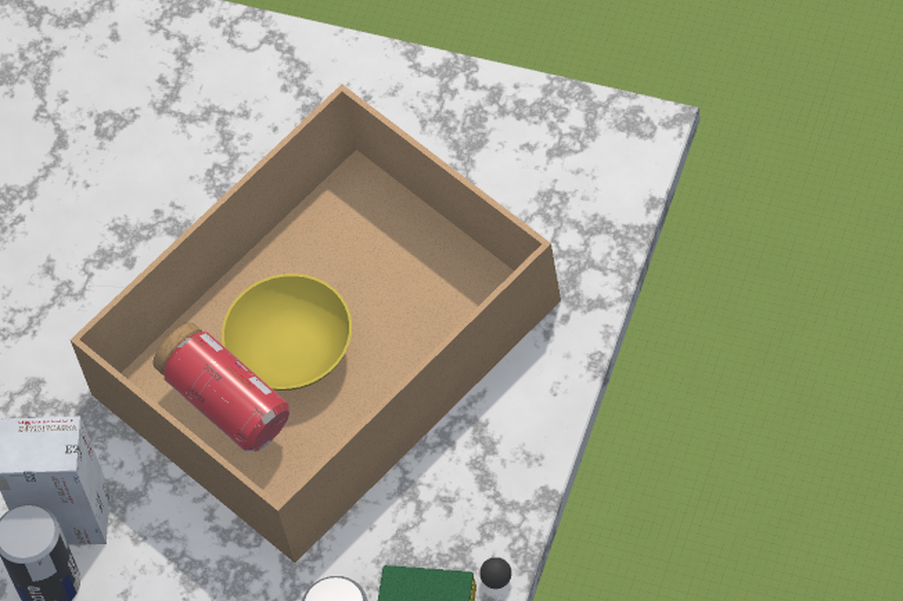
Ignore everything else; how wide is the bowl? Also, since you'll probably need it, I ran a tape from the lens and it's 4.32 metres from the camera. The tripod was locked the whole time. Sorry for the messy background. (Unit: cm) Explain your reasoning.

Depth ~ 432.0 cm (your figure)
Opposite edges: (246, 288), (334, 366)
Apparent size = sqrt((334 - 246)**2 + (366 - 288)**2) = 118 px
Focal length ~ 4150 px
Physical size = depth * apparent size / focal length = 432.0 * 118 / 4150 = 12.3 cm
